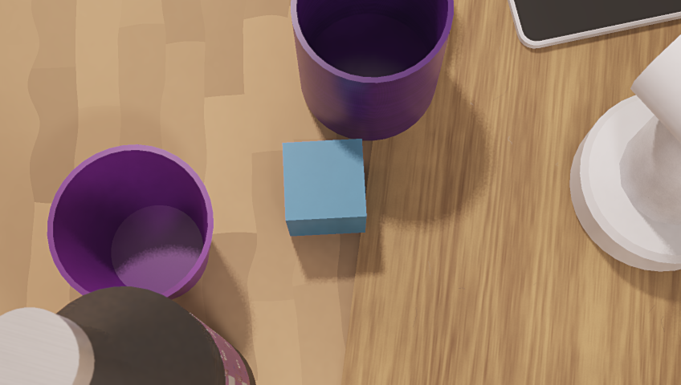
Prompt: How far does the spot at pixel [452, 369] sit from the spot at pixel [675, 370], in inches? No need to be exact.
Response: approximately 5 inches

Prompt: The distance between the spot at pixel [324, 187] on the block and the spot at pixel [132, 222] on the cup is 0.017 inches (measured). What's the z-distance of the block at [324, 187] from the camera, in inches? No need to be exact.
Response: approximately 22 inches

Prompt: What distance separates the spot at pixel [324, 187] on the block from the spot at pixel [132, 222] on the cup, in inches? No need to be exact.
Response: Roughly 5 inches. The 0.017 inches figure must have the wrong number or unit.

